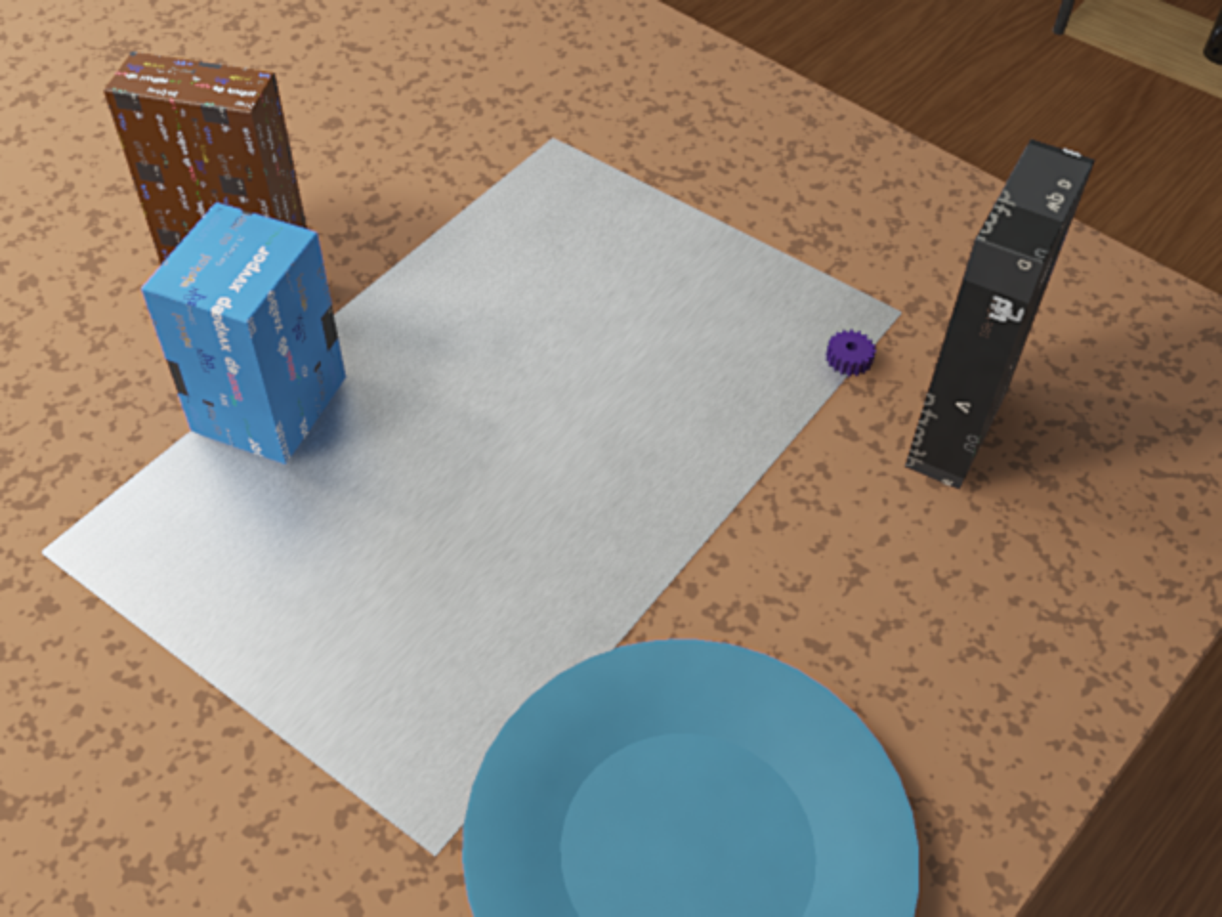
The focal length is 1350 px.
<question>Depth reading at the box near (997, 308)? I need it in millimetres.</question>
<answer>685 mm</answer>
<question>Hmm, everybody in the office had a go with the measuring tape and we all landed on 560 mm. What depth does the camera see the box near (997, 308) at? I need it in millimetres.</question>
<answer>560 mm</answer>
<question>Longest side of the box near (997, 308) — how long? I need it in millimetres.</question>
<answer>163 mm</answer>
